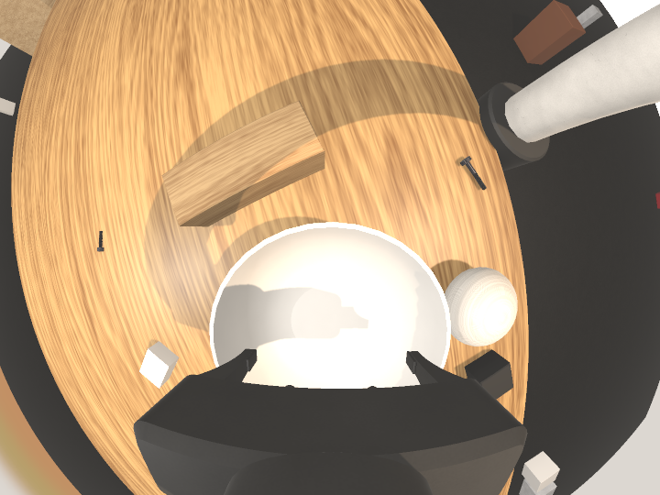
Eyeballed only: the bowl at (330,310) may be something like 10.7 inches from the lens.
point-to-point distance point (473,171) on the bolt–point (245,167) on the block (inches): 7.6
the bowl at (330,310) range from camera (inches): 8.6
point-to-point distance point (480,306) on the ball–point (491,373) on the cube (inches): 3.7
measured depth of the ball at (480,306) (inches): 6.4
